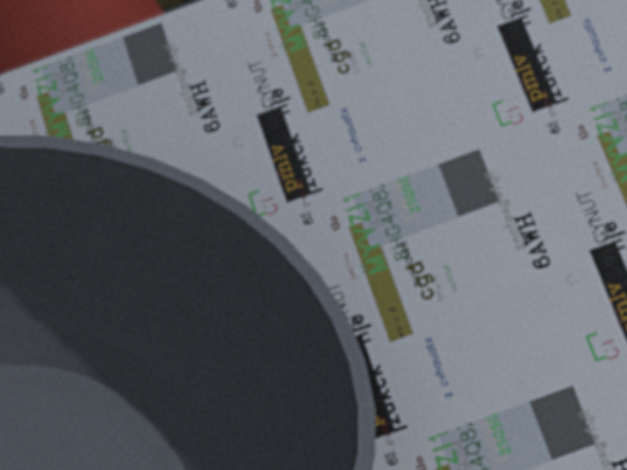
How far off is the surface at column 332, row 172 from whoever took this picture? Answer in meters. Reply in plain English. The surface at column 332, row 172 sits 0.36 m from the camera.
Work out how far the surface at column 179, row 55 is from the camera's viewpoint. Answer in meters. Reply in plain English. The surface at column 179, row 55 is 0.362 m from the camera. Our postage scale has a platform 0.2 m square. The scene depth at the surface at column 179, row 55 is 0.362 m.
